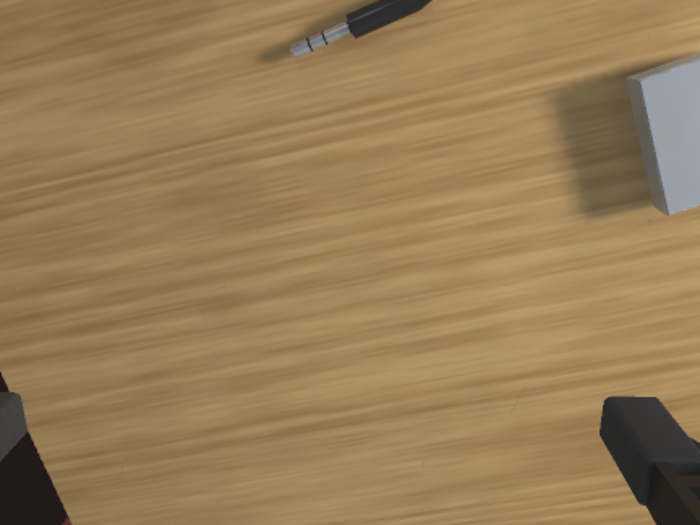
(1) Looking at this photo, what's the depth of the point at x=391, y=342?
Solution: 35.1 centimetres
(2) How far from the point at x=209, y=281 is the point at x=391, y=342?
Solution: 10.4 centimetres
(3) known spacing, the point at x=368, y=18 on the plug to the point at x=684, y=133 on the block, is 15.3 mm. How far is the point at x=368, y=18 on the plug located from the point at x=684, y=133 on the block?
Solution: 15.3 mm can't be right. It looks like about 15.3 centimetres.
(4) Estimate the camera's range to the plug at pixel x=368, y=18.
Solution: 28.7 centimetres
